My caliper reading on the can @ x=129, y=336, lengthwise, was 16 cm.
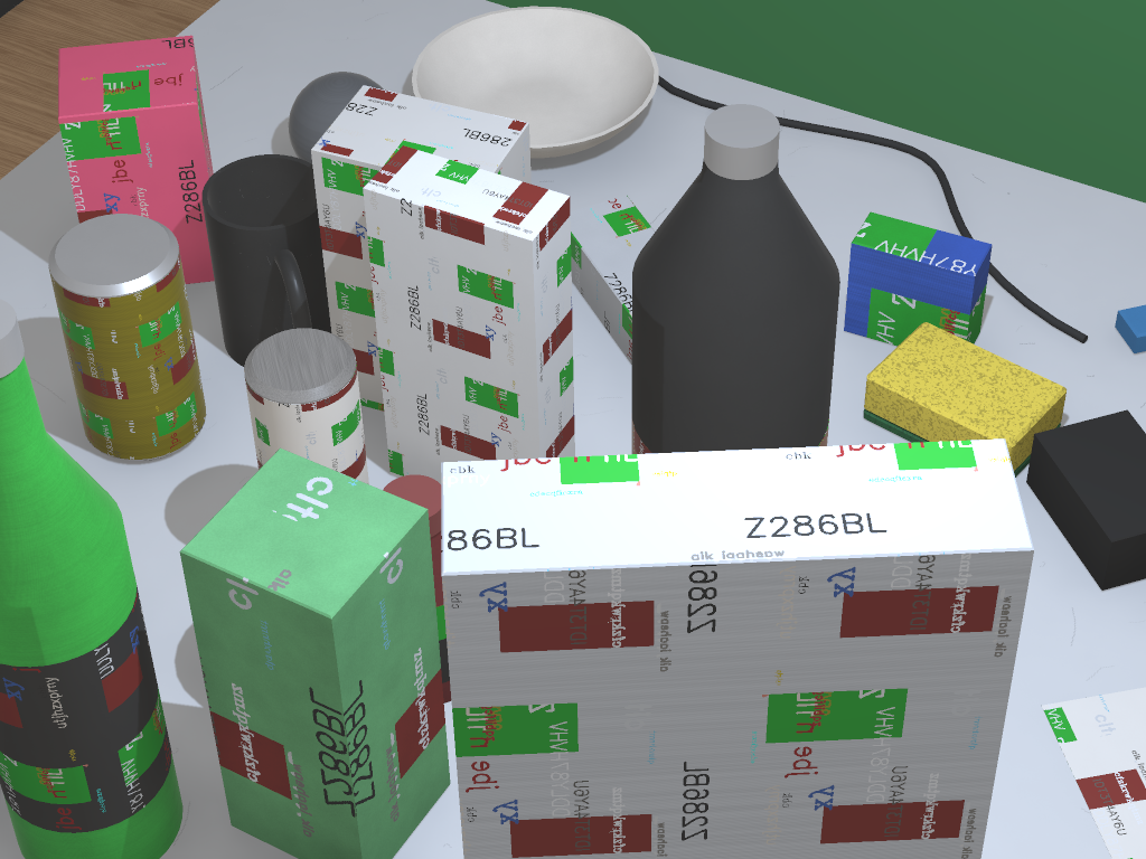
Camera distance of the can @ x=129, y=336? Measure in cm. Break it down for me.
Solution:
Real size = 16.0 cm (your figure)
Endpoints: (105, 215), (154, 458)
Apparent size = √((154 − 105)² + (458 − 215)²) = 248 px
Focal length ≈ 2330 px
Distance = focal length × real size / apparent size = 2330 × 16.0 / 248 = 150.3 cm
